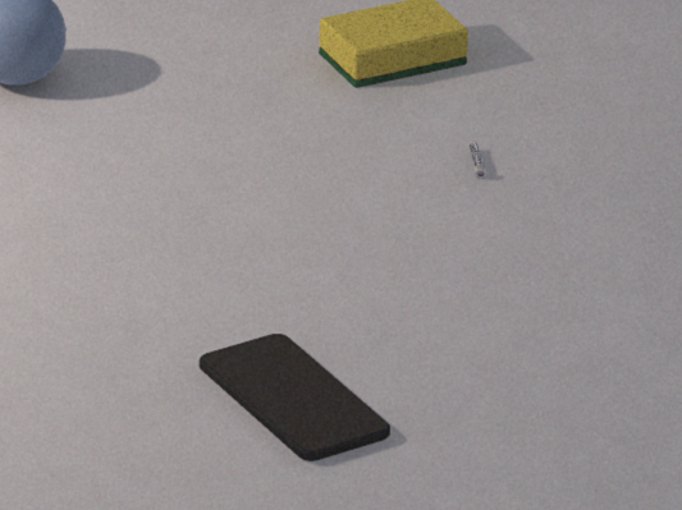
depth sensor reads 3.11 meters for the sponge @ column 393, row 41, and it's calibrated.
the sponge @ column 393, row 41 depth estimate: 3.11 meters
